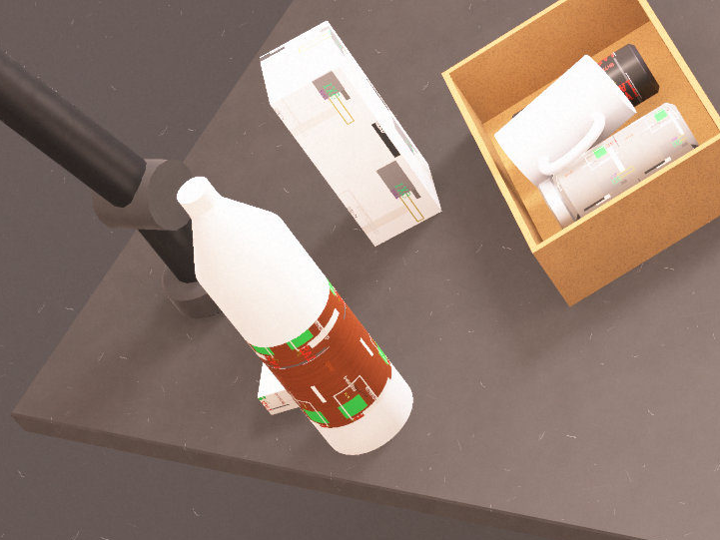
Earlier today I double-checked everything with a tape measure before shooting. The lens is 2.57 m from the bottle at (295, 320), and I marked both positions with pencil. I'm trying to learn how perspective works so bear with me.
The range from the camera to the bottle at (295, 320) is 2.57 m.
